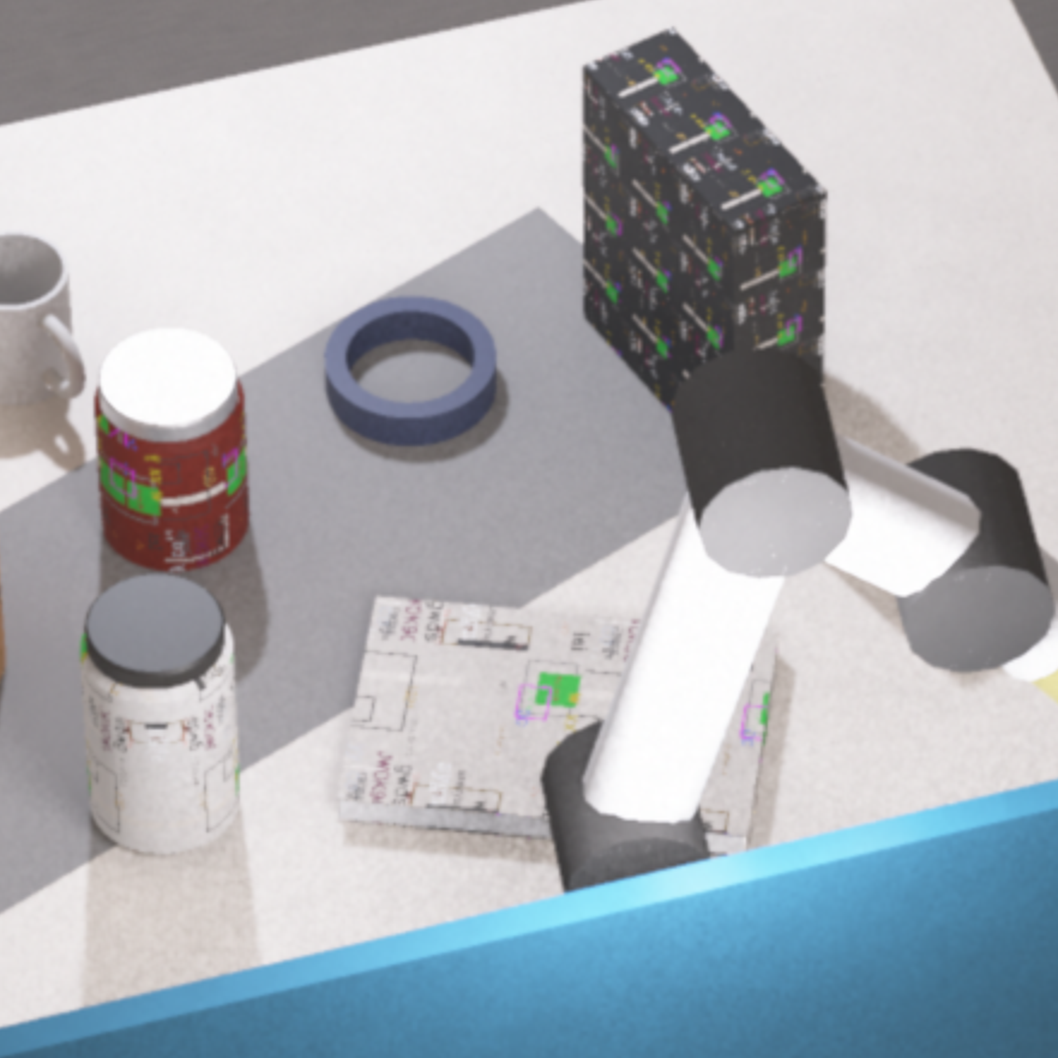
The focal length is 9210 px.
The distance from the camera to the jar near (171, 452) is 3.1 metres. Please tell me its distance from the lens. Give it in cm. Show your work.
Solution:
Depth = 310.0 cm (your figure)
Answer: 310.0 cm
